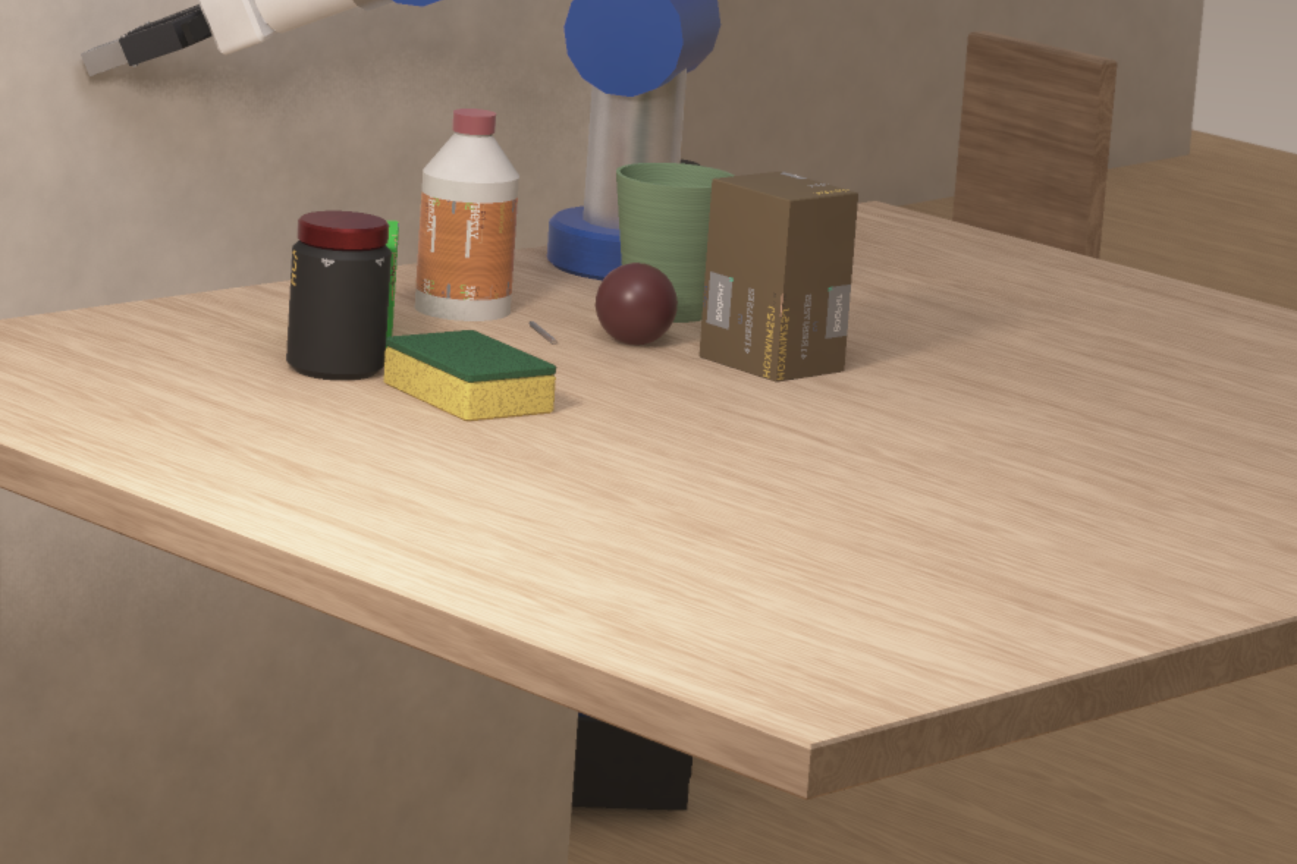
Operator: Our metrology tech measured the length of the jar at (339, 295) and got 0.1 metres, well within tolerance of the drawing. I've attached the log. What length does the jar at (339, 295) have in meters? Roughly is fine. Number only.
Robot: 0.1
